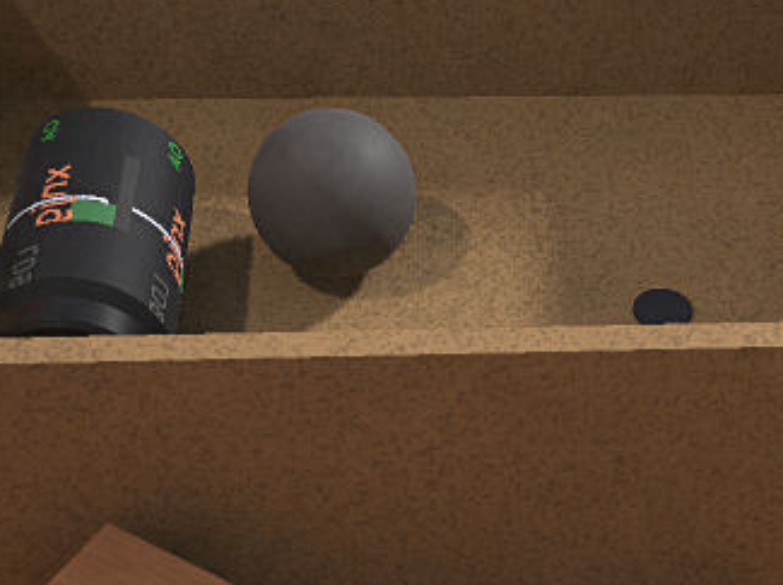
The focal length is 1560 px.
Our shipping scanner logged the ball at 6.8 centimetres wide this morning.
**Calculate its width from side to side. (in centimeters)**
6.8 centimetres

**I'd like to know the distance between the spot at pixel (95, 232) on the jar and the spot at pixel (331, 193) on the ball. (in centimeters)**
~9.5 centimetres

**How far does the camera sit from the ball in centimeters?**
~62.9 centimetres

